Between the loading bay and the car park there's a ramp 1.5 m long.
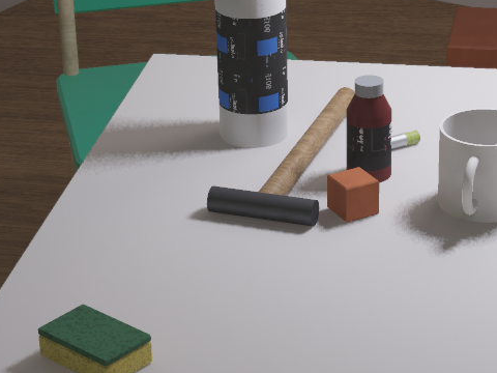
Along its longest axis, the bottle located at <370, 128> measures 0.1 m.
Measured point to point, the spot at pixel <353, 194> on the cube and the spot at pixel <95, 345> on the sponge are 0.36 m apart.
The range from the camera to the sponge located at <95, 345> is 1.45 m.
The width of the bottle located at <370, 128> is 0.05 m.
